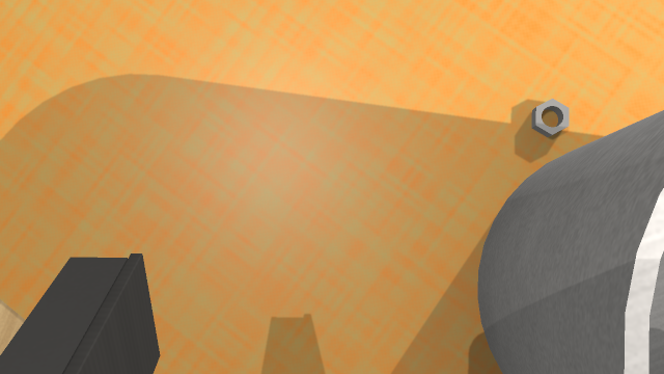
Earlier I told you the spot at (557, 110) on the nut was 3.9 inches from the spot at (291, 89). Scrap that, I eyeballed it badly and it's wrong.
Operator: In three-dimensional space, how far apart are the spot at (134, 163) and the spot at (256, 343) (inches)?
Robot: My estimate is 2.7 inches.
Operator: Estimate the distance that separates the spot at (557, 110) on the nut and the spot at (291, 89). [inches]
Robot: Close to 3.2 inches.
